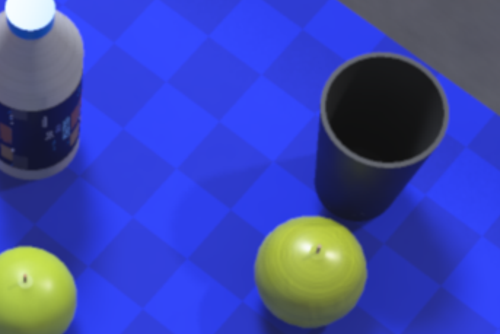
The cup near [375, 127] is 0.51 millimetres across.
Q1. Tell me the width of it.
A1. That 0.51 millimetres doesn't fit this picture. I'd estimate 79 millimetres.

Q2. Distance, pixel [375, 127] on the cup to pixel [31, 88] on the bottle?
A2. ~255 millimetres.

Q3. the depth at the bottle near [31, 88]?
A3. ~1148 millimetres.

